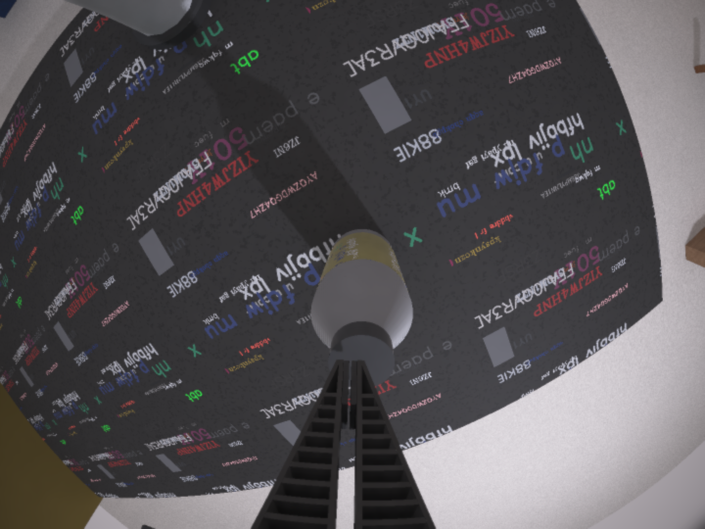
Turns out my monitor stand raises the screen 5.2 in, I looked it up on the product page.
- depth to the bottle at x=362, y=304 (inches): 6.2
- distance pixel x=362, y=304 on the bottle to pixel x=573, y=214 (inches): 10.1
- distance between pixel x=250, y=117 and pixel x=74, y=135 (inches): 9.4
